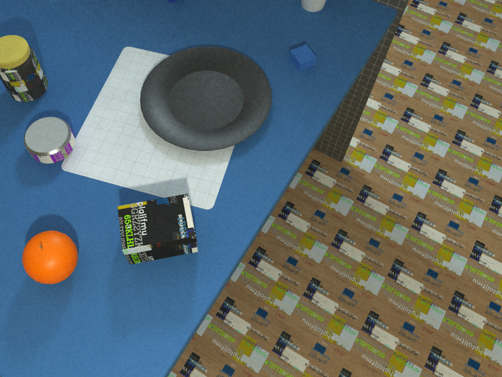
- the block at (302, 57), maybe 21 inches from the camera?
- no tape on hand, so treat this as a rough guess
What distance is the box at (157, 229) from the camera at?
28.8 inches
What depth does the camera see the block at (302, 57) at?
37.1 inches
